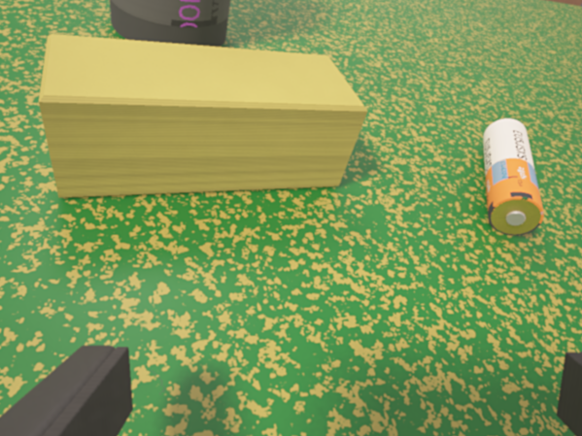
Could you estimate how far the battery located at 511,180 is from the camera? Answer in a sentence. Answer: I'd estimate 0.187 metres.
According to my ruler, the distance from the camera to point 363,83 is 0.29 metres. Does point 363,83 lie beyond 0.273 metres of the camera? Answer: yes
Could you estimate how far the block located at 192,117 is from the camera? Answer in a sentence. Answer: That's 0.154 metres.
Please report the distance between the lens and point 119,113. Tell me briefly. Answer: Depth: 0.144 metres.
